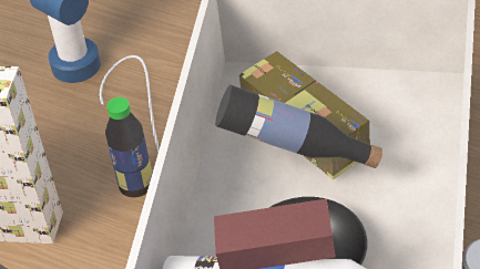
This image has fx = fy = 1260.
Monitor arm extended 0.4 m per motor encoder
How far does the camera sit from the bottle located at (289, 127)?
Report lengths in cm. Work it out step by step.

Physical span ≈ 23.7 cm
Edges: (220, 104), (380, 158)
Span in the image = √((380 − 220)² + (158 − 104)²) = 169 px
Distance = focal length × physical span ÷ span in the image = 1260 × 23.7 ÷ 169 = 176.7 cm
